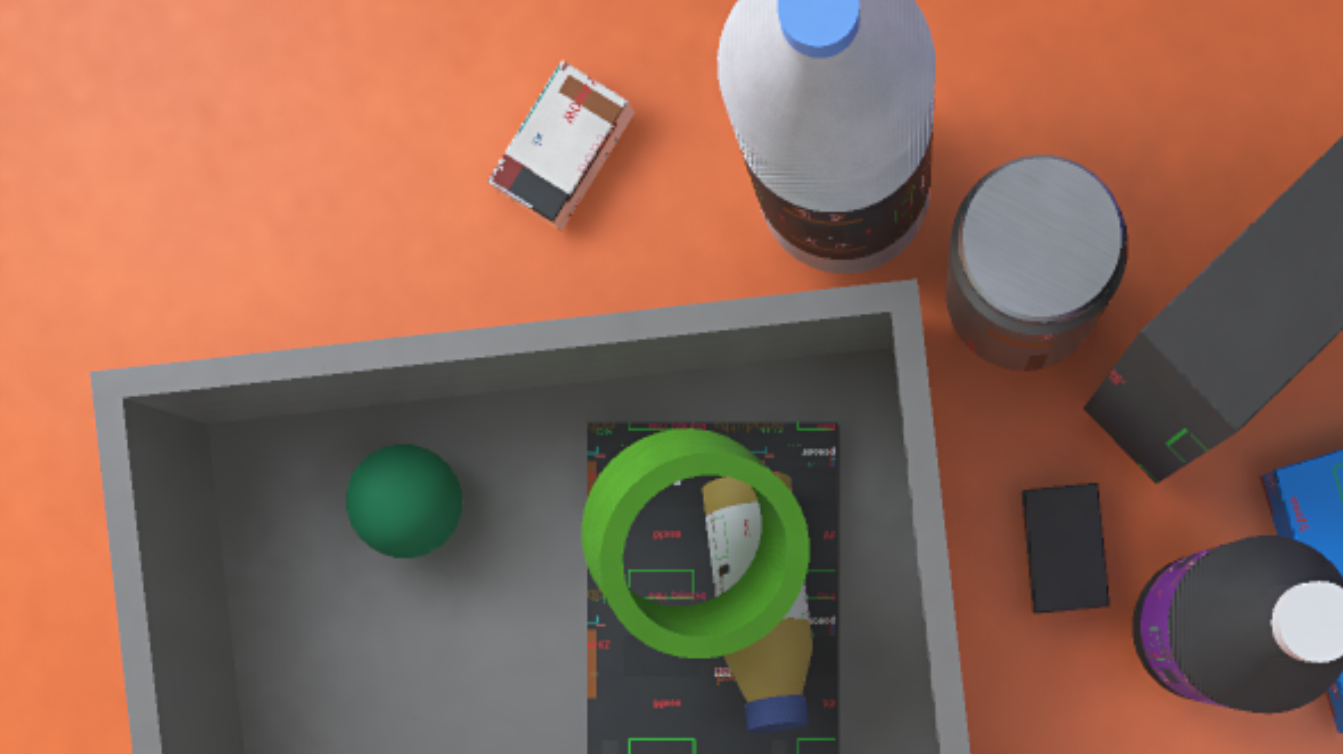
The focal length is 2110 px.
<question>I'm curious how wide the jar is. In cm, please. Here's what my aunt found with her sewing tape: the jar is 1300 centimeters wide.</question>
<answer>About 7.6 centimeters, going by the photo. Is 1300 centimeters a typo?</answer>
